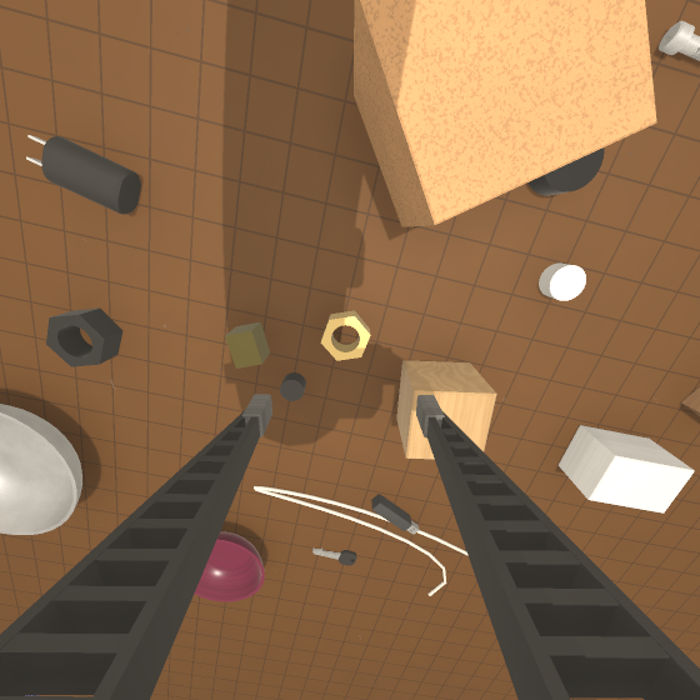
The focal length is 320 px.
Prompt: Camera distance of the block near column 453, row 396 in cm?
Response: about 20.7 centimetres

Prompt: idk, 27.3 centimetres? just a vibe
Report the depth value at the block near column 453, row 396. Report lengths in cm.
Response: about 20.7 centimetres

